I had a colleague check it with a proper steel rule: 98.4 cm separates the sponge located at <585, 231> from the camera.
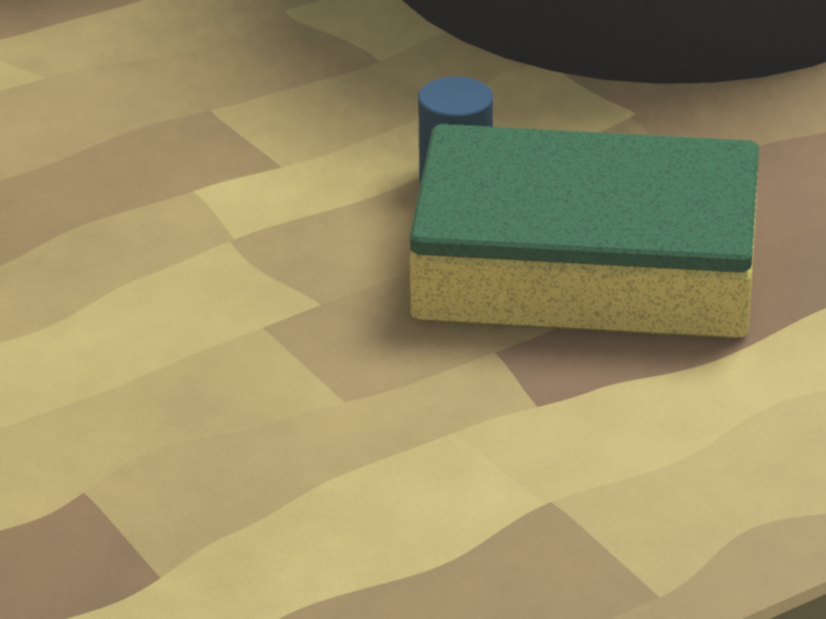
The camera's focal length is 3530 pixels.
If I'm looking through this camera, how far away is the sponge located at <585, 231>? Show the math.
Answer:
Distance from the camera = 98.4 cm, as given
There's nothing to calculate: the depth is 98.4 cm.
